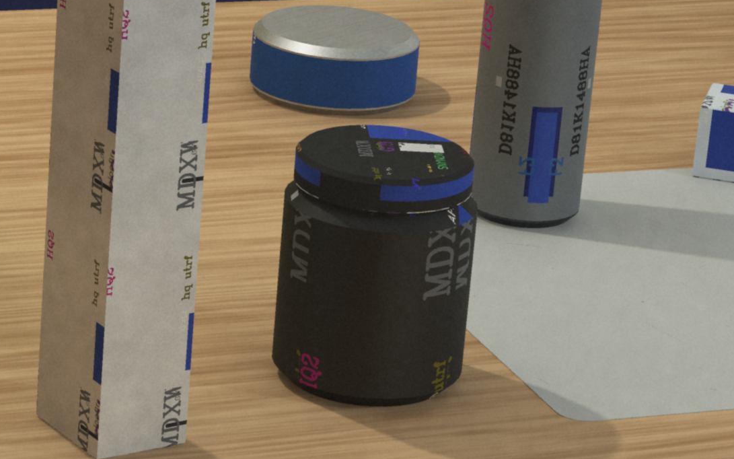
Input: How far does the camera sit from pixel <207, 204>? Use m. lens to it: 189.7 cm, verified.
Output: 1.897 metres
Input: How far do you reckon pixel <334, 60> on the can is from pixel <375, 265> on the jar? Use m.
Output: 0.482 metres
